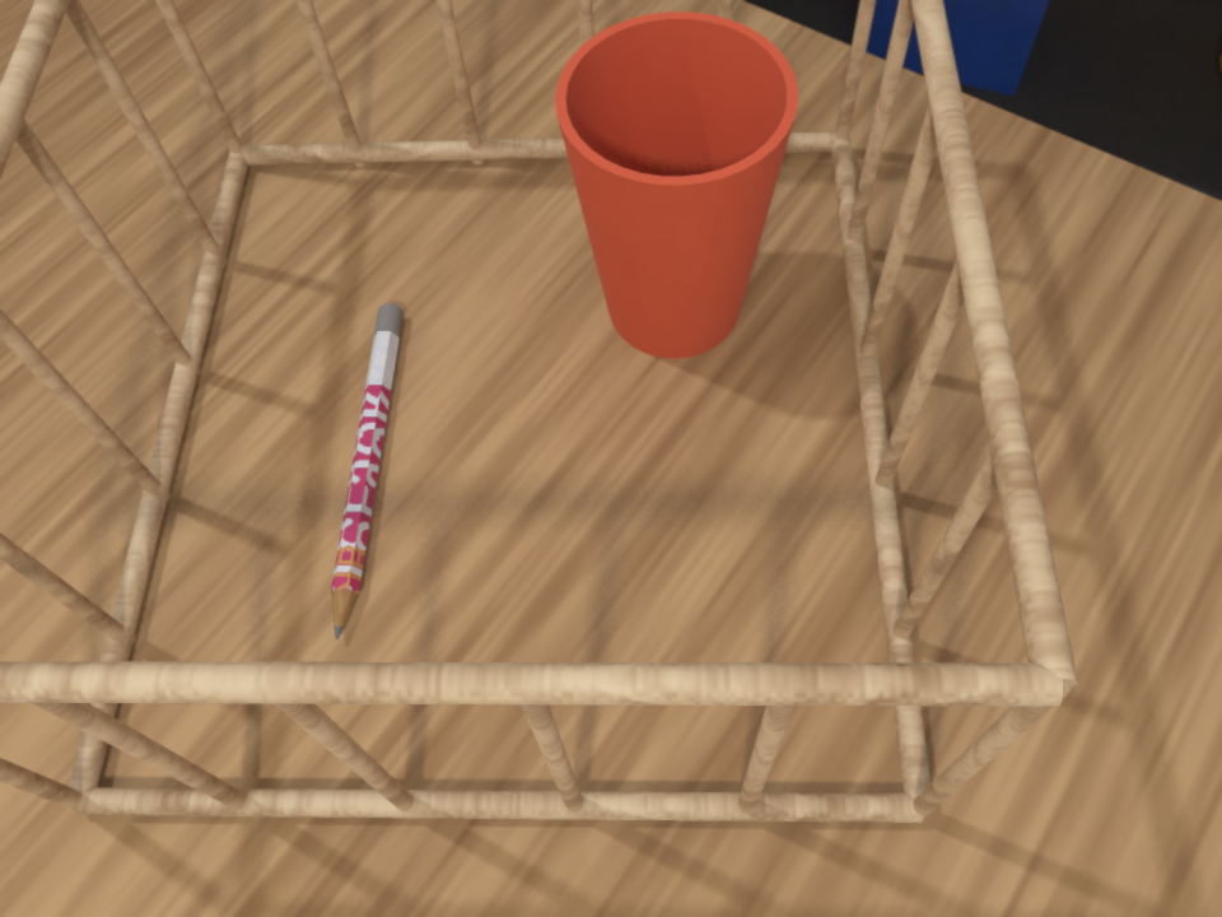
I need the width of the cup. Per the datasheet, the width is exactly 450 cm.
It looks closer to 6 cm, so I'd double-check that 450 cm.
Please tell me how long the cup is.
10 cm.
